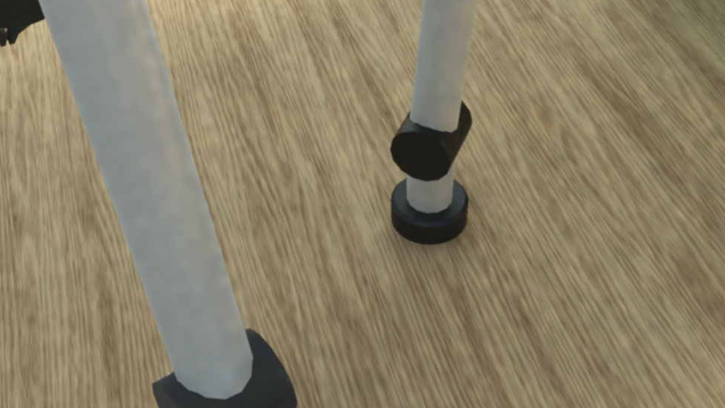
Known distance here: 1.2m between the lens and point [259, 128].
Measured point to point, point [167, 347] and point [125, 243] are 0.34m apart.
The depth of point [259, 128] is 1.2m.
